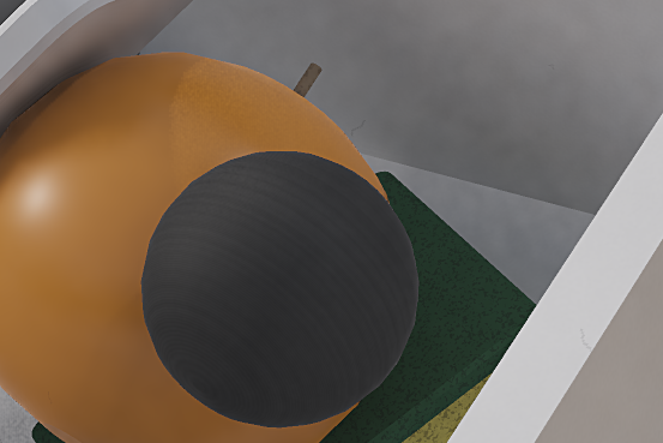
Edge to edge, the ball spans 4 cm.
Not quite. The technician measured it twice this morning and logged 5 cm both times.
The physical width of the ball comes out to 5 cm.
